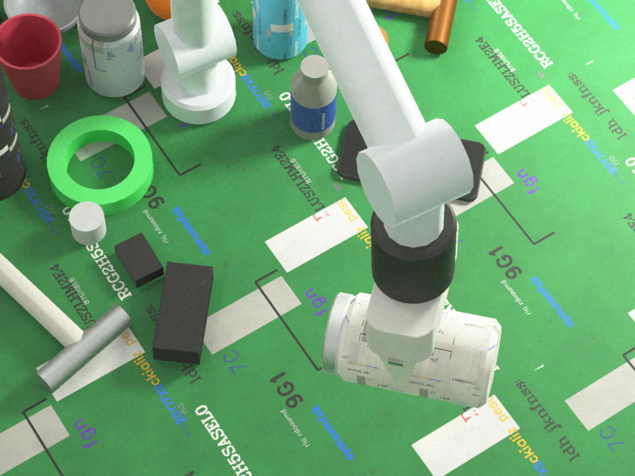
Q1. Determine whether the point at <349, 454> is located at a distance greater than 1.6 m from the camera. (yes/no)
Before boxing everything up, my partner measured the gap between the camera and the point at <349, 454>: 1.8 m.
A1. yes

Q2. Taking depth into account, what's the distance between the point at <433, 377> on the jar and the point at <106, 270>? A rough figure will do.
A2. 0.5 m

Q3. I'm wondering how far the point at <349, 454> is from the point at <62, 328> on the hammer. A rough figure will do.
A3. 0.3 m

